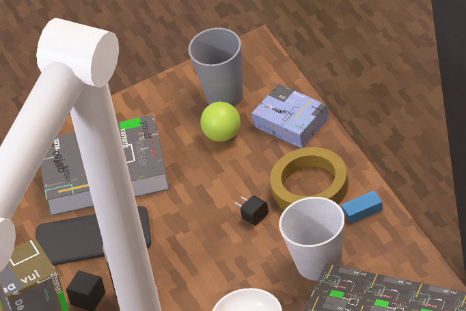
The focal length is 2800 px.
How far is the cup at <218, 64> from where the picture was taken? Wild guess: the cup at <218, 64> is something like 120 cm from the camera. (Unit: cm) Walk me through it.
Physical span ~ 6.6 cm
Edges: (195, 68), (241, 66)
Span in the image = sqrt((241 - 195)**2 + (68 - 66)**2) = 46 px
Distance from the camera = focal length * physical span / span in the image = 2800 * 6.6 / 46 = 401.7 cm
